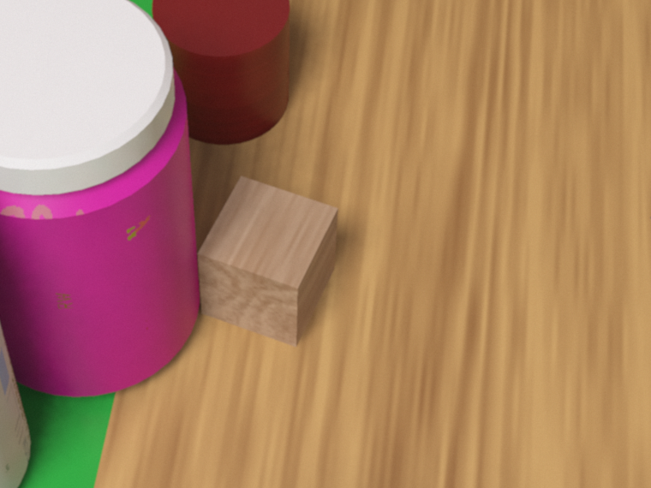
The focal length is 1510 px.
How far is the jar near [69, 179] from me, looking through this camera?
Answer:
around 16.3 in
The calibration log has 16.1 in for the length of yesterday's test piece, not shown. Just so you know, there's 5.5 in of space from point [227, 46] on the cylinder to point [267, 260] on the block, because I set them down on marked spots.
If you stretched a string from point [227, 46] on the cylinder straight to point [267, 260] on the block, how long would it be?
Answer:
5.5 in
